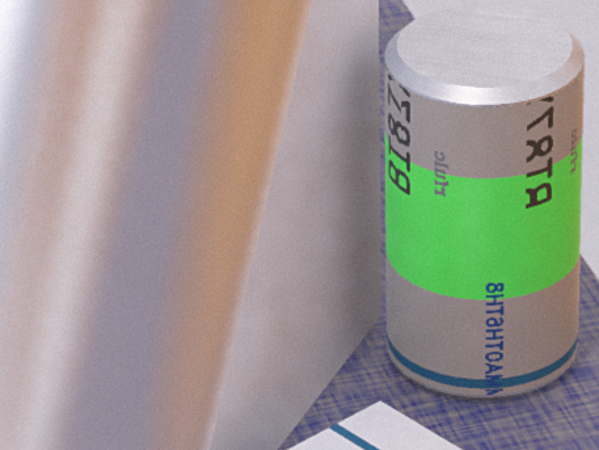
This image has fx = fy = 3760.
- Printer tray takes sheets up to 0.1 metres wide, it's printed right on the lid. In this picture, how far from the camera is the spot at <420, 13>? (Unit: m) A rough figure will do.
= 3
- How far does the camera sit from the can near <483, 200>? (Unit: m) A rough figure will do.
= 1.2
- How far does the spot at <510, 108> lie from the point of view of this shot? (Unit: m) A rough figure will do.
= 1.2
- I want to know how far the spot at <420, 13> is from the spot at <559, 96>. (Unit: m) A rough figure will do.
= 1.7
